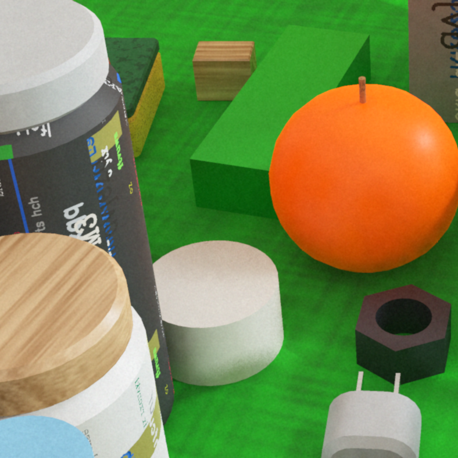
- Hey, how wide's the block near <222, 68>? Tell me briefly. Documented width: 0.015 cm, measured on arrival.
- 0.015 cm can't be right. It looks like about 2.9 cm.
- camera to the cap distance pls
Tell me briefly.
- 43.9 cm from the camera.
